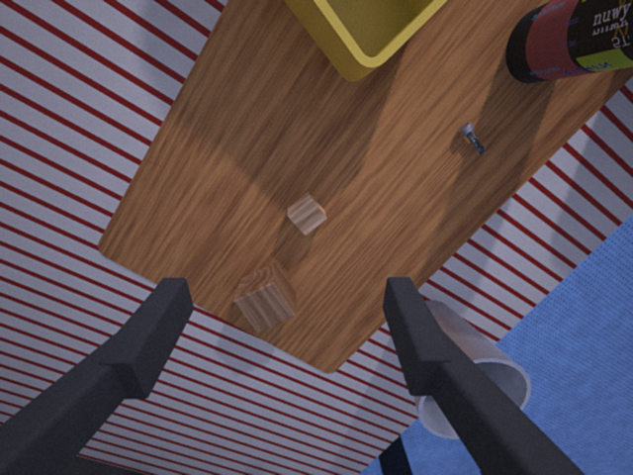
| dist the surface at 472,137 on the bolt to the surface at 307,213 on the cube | 13.1 centimetres |
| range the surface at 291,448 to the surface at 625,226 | 157 centimetres |
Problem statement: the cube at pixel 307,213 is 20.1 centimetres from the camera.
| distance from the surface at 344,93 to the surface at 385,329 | 21 centimetres |
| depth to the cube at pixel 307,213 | 20.1 centimetres |
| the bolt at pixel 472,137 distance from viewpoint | 20.1 centimetres |
